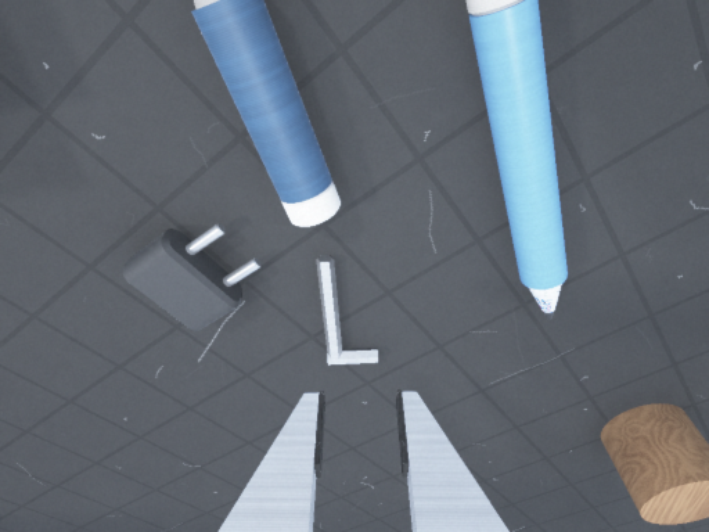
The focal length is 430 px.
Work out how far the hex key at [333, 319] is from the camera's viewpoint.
It's roughly 7.3 inches from the lens.
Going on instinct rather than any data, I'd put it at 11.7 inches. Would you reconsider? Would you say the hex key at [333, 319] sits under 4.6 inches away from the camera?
nope
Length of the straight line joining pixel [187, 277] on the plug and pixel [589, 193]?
Roughly 6 inches in a straight line.
